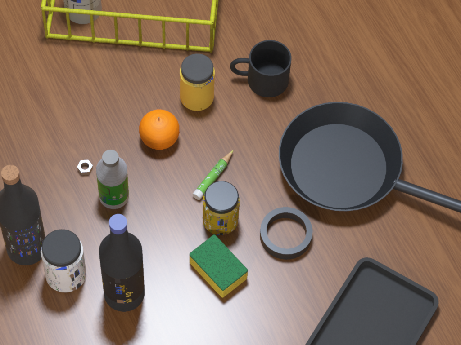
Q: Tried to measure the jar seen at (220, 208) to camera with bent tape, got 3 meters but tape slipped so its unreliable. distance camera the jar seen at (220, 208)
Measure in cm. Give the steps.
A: Physical size ≈ 6.7 cm
Edges: (202, 207), (238, 209)
Size in the image = sqrt((238 - 202)^2 + (209 - 207)^2) = 36 px
Focal length ≈ 1470 px
Depth = focal length * physical size / size in the image = 1470 * 6.7 / 36 = 273.6 cm
